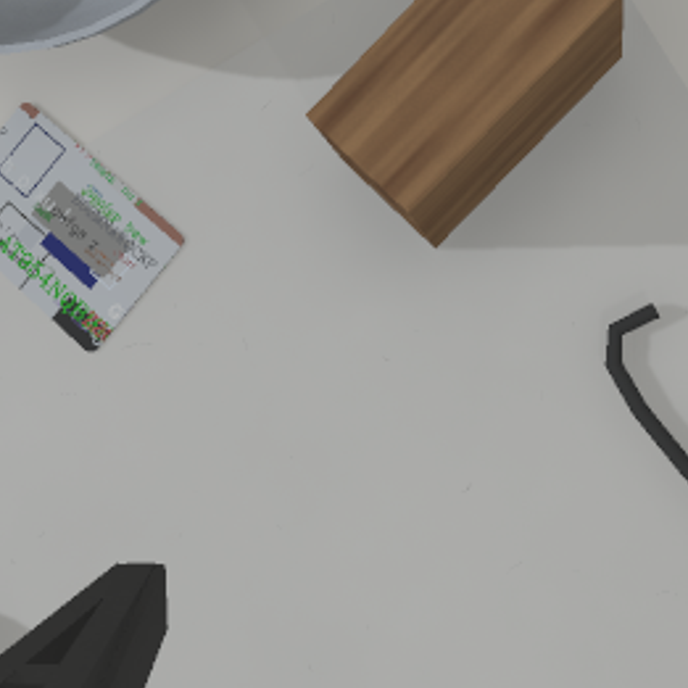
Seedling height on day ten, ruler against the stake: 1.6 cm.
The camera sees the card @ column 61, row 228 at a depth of 42 cm.
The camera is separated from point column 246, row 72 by 41.2 cm.
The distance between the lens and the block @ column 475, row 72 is 33.6 cm.
